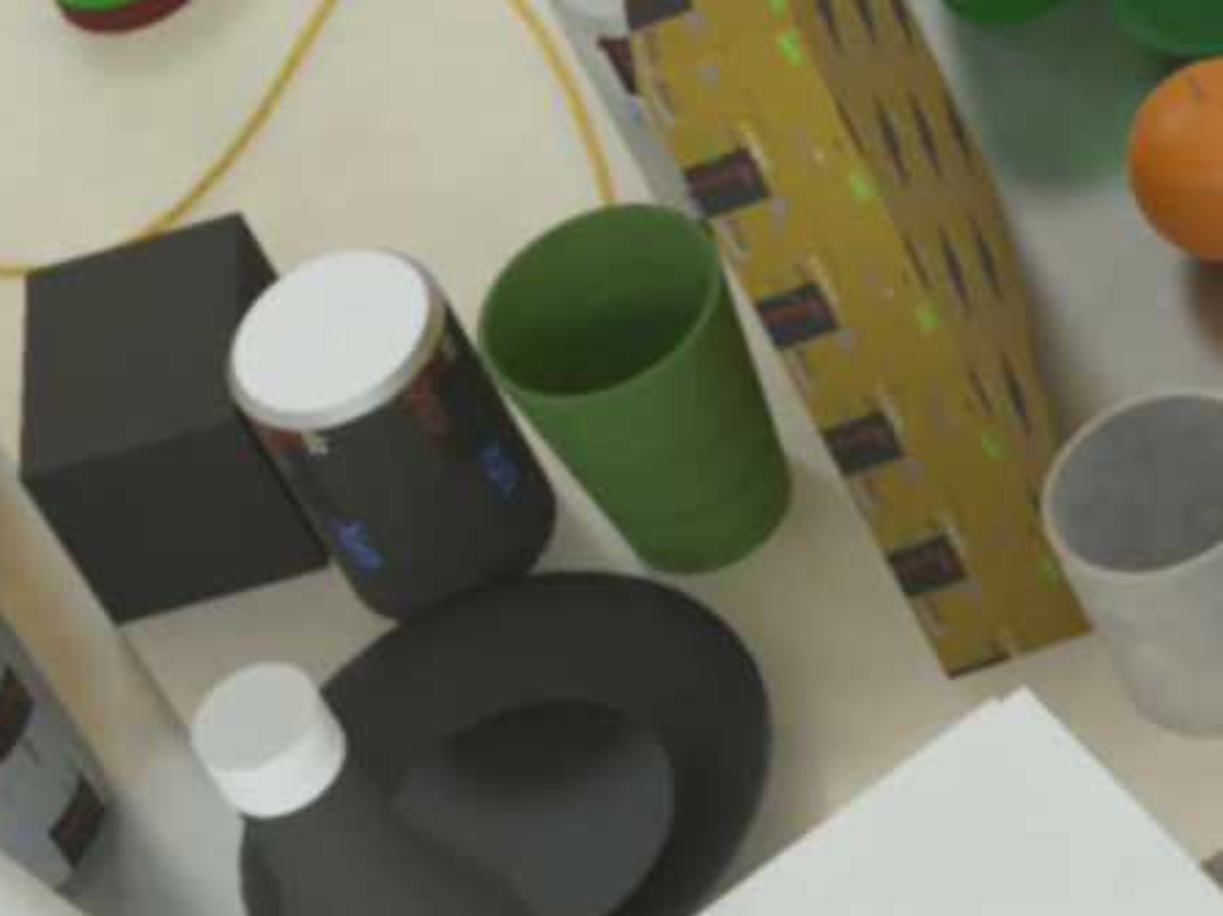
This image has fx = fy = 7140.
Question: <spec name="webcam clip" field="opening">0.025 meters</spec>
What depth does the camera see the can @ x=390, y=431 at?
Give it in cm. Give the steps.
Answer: Actual size ~ 11.7 cm
Opposite edges: (296, 270), (476, 584)
Size in the image = sqrt((476 - 296)**2 + (584 - 270)**2) = 362 px
Distance = focal length * actual size / size in the image = 7140 * 11.7 / 362 = 230.8 cm
